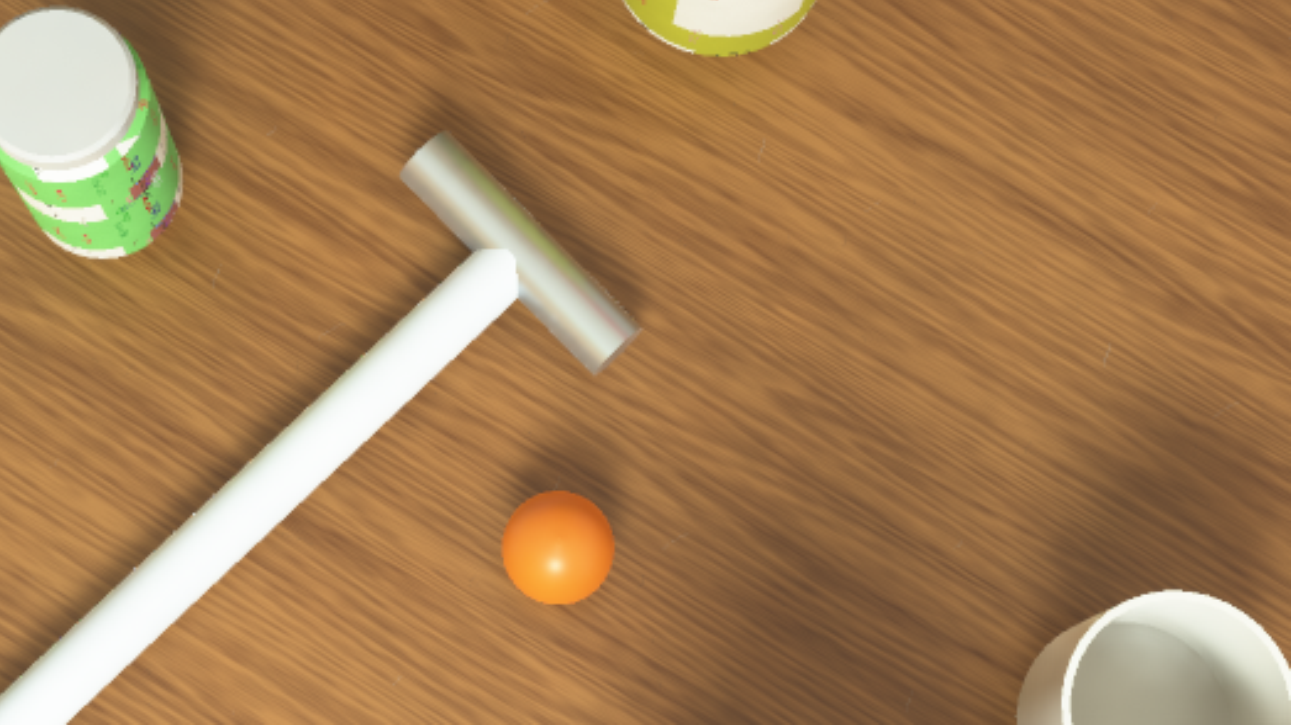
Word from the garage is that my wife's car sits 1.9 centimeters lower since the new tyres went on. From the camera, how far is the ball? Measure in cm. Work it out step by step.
True span ≈ 4.2 cm
Edges: (502, 547), (613, 547)
Apparent span = 613 − 502 = 111 px
Focal length ≈ 2970 px
Distance = focal length × true span ÷ apparent span = 2970 × 4.2 ÷ 111 = 112.4 cm
